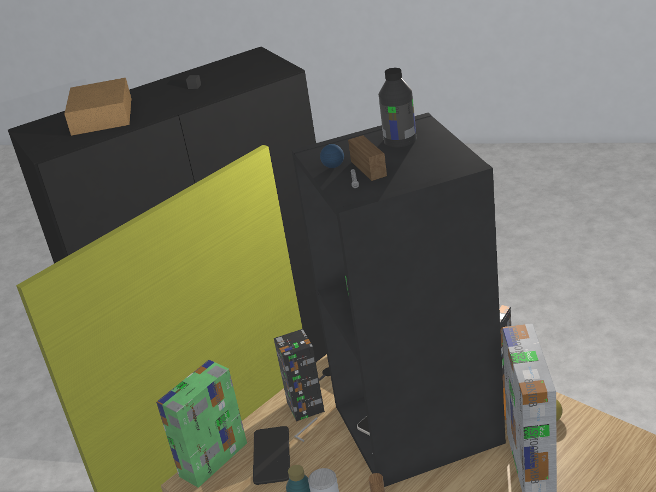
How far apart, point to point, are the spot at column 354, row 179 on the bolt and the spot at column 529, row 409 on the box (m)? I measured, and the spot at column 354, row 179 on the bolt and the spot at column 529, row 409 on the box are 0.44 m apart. 0.44
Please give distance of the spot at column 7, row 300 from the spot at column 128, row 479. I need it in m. 1.87
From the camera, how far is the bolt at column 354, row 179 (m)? 1.38
